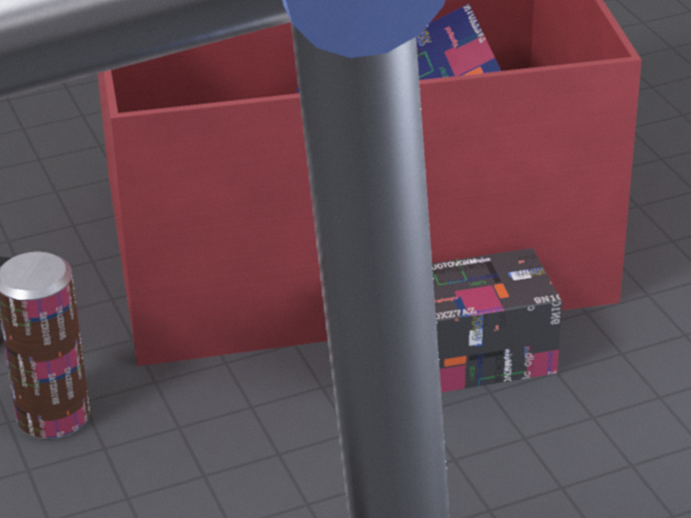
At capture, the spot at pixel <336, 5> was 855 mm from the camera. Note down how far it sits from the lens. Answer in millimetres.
855 mm
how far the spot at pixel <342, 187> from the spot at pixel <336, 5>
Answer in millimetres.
roughly 119 mm
